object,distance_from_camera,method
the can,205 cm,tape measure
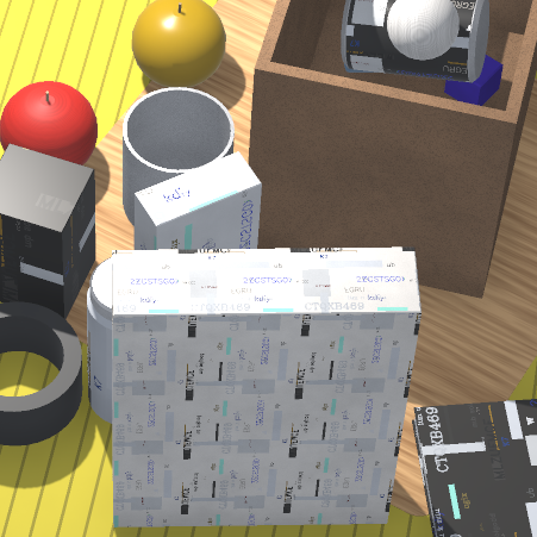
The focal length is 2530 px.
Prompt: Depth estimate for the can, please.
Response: 205 cm.

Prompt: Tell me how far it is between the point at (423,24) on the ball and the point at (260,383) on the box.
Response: 37 cm.

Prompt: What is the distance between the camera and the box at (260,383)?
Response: 177 cm.

